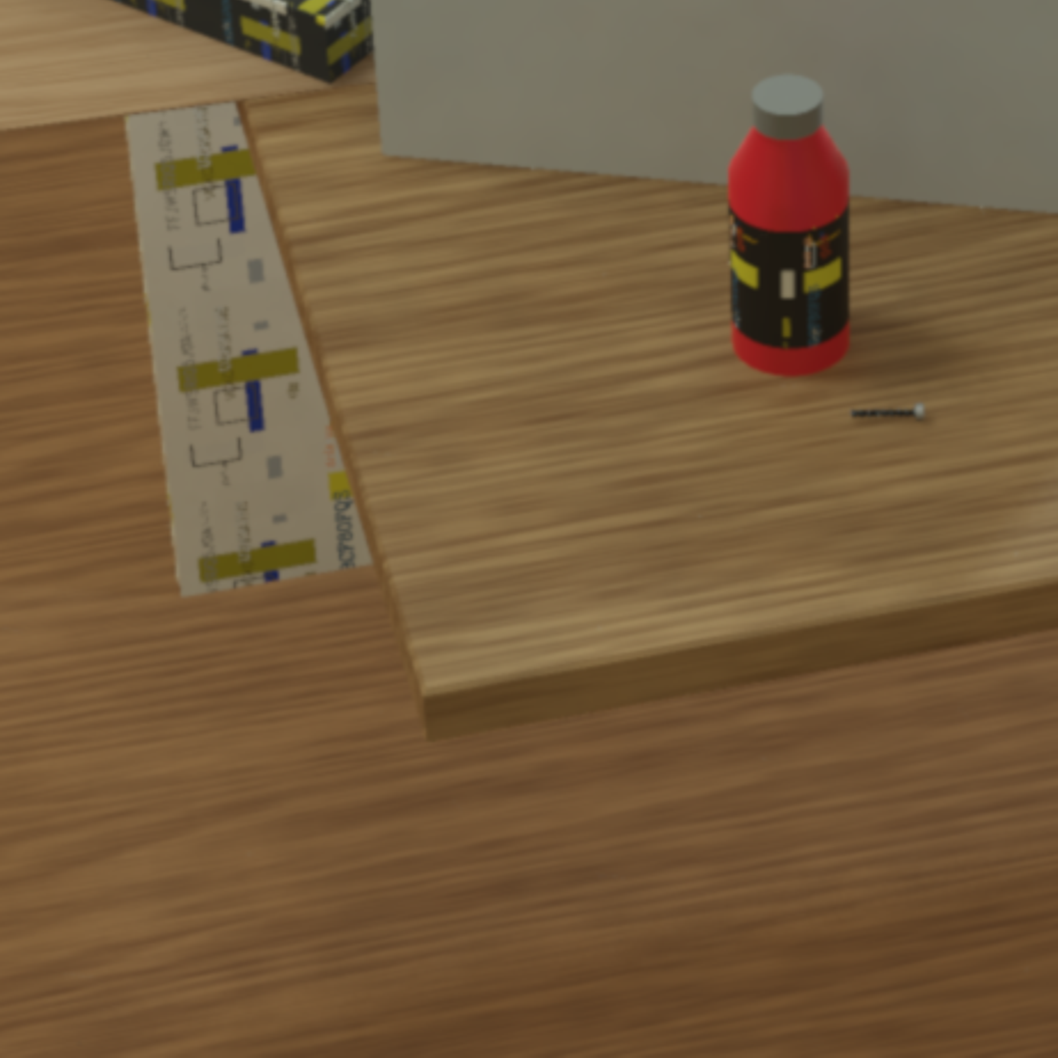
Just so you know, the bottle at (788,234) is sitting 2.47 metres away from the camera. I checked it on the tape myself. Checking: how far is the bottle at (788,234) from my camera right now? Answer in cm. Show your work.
Depth ≈ 247.0 cm, as given
There's nothing to calculate: the depth is 247.0 cm.
